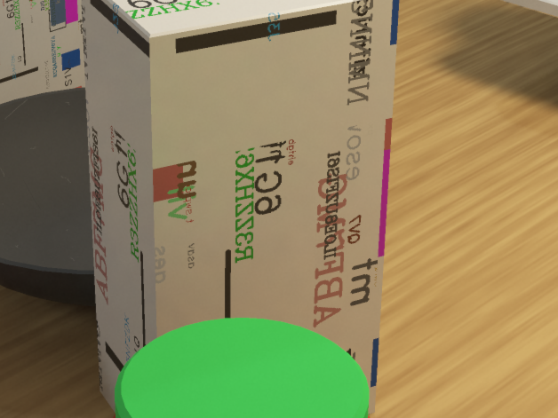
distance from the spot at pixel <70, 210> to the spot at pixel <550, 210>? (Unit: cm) 23.2 cm
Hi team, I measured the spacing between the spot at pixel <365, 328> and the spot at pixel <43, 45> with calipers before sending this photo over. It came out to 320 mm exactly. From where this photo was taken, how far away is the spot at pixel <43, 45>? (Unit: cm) 83.3 cm
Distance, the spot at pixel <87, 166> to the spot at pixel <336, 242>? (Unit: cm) 23.9 cm
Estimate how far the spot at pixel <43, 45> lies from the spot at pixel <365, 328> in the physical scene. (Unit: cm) 32 cm
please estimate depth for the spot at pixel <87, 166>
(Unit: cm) 77.1 cm
